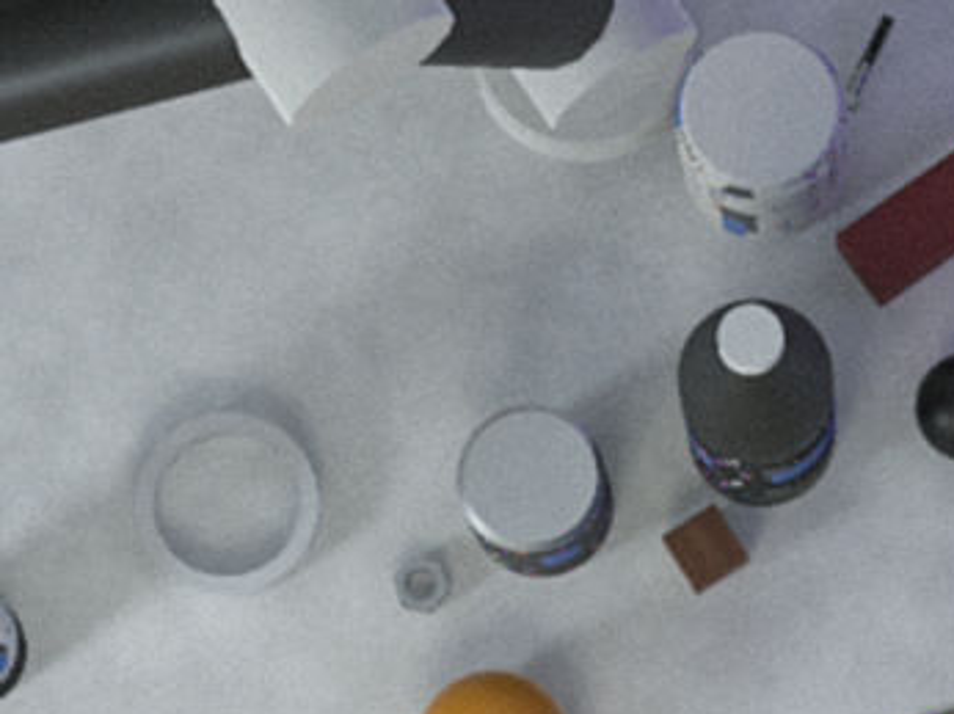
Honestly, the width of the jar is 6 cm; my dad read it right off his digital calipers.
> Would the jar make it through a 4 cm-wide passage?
no
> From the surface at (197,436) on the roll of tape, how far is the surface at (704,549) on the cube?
19 cm
